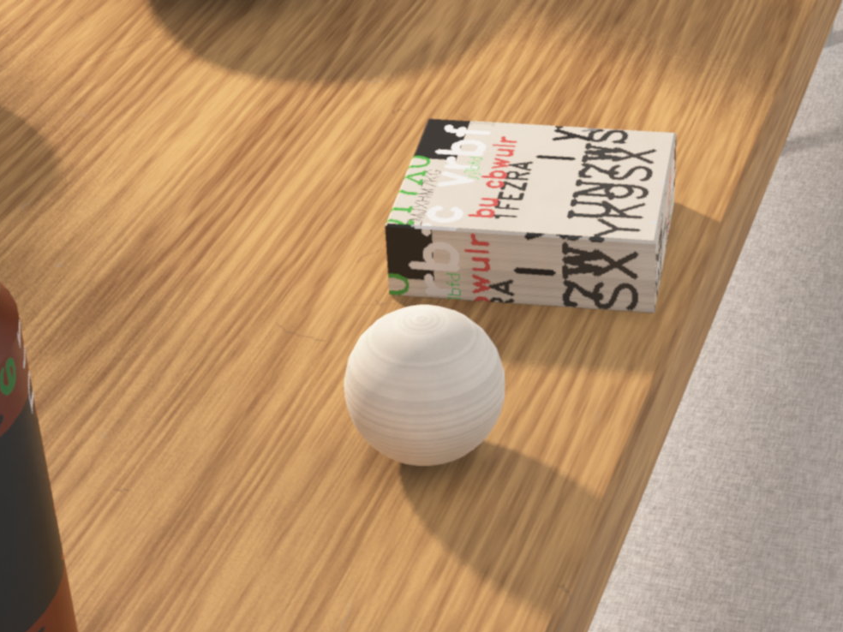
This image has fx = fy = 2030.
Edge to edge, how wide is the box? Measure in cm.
8.3
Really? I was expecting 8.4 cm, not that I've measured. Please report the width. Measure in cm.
8.3
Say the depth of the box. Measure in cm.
60.7
